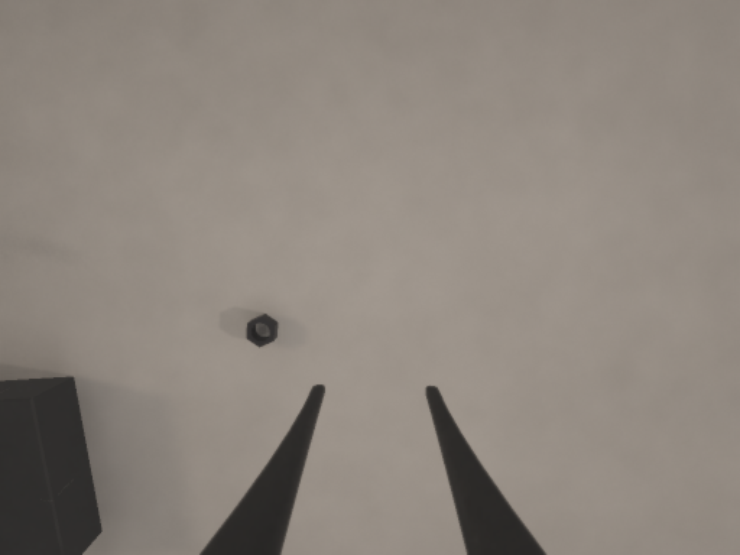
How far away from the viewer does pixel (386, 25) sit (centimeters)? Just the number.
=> 15.8
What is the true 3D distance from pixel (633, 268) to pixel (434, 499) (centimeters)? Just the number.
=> 15.1
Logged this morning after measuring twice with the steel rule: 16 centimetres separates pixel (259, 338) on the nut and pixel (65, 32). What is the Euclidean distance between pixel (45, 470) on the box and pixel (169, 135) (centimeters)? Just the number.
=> 16.1
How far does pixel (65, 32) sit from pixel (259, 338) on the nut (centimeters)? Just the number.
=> 16
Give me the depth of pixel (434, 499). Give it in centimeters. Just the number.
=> 19.5
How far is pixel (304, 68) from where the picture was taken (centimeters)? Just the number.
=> 16.5
